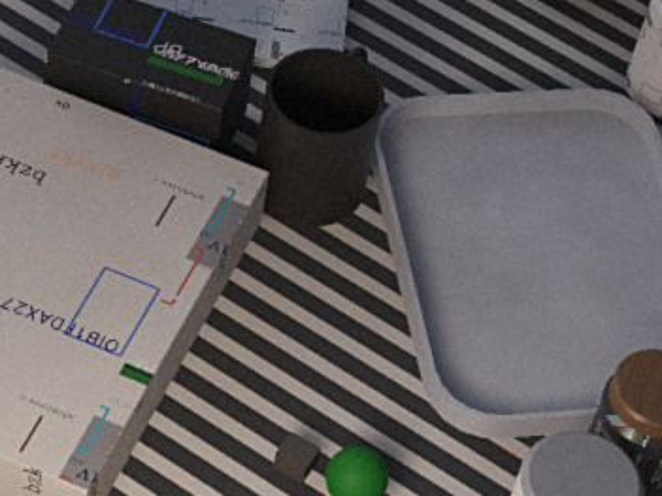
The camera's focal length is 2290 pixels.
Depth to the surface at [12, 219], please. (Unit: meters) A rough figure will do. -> That's 1.5 m.
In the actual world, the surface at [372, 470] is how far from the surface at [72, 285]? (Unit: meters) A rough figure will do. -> The distance is about 0.2 m.
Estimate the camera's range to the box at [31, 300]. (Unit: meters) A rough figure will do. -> Approximately 1.4 m.
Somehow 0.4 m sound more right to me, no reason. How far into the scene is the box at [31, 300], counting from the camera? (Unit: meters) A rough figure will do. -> About 1.4 m from the camera.
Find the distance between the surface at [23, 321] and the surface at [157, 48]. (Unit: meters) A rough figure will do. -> It comes to 0.2 m.
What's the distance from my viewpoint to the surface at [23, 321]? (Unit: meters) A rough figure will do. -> The camera is 1.4 m from the surface at [23, 321].
